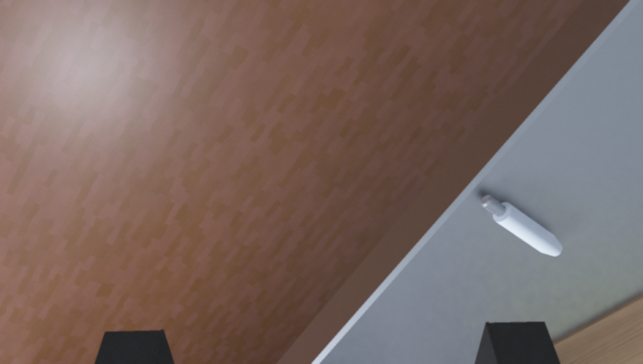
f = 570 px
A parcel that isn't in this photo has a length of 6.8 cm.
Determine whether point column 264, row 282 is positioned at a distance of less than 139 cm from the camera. yes
